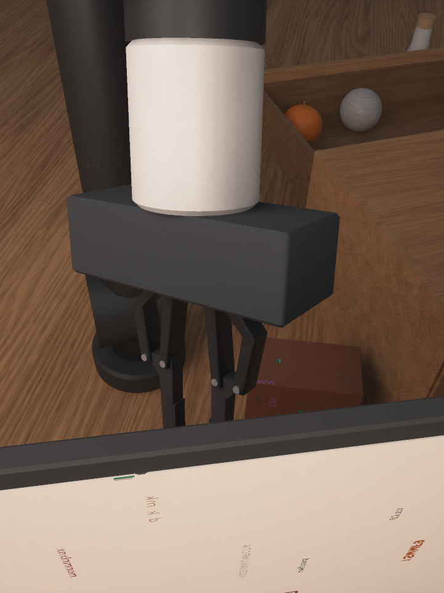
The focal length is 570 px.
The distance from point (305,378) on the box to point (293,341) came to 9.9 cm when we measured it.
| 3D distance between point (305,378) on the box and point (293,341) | 9.9 cm |
